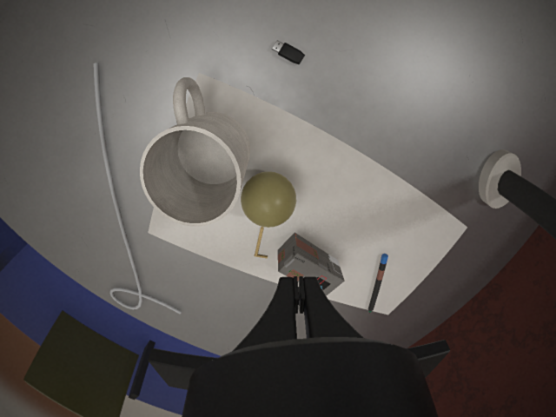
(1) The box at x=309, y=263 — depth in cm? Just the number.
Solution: 28
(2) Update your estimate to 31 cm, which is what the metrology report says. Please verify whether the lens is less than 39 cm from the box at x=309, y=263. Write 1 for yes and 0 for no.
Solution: 1
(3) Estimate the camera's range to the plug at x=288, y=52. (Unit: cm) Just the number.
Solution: 23
